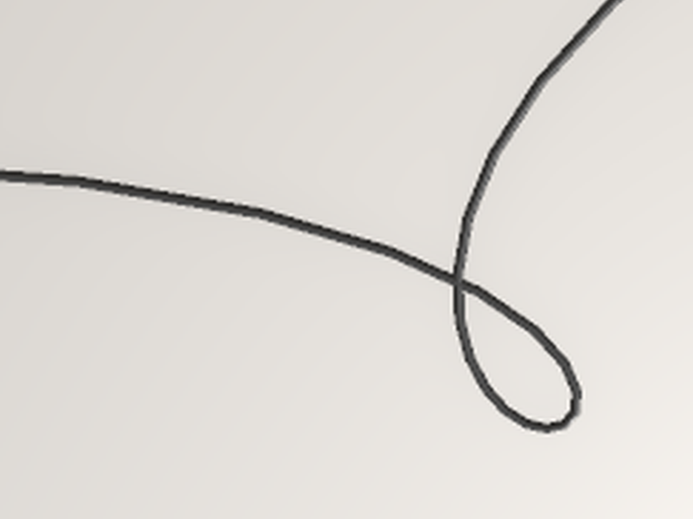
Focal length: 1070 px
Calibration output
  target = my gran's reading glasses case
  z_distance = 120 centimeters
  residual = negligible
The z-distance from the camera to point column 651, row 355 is 39 centimeters.
